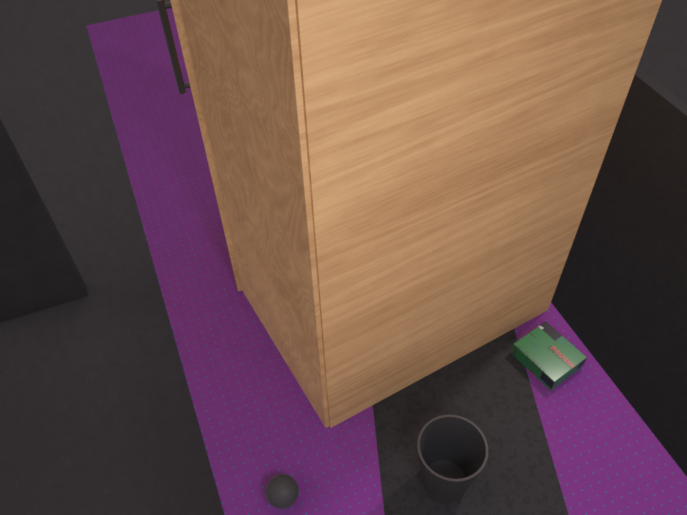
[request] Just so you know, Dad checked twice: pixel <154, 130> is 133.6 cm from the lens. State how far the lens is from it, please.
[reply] 133.6 cm
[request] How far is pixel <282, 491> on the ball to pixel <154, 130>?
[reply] 83.1 cm
